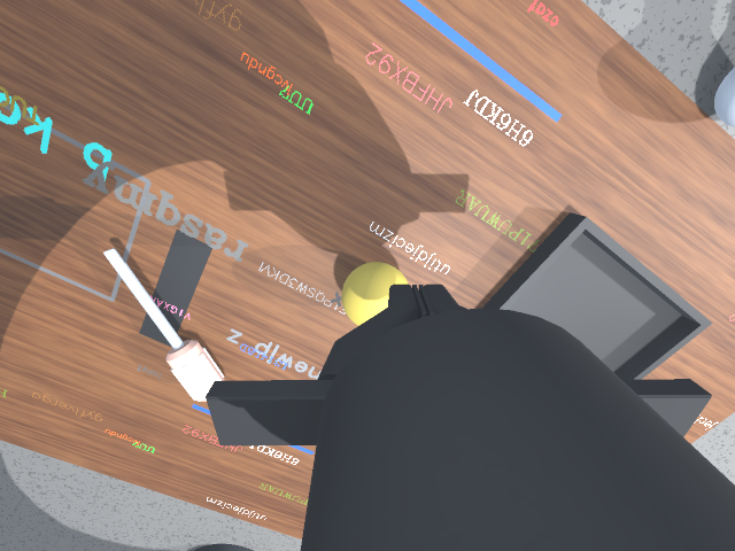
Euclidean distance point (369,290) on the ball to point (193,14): 6.1 inches.
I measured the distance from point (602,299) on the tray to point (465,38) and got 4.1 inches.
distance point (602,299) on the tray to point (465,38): 4.1 inches.
